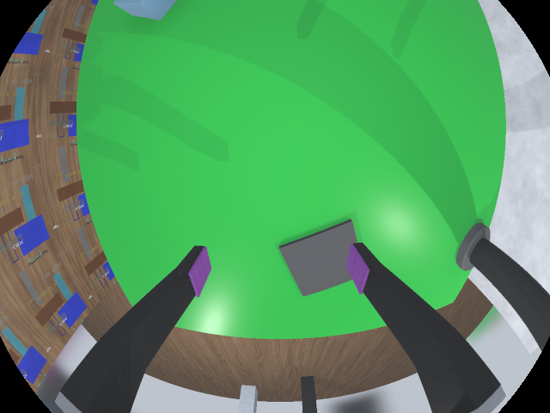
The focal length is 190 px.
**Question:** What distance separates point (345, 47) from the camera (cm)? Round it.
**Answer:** 13

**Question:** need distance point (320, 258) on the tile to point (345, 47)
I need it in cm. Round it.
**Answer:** 22

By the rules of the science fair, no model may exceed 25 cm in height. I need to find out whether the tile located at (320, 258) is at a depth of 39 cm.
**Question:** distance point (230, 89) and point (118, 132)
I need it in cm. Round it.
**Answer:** 15

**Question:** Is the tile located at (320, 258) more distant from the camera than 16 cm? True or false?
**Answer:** true

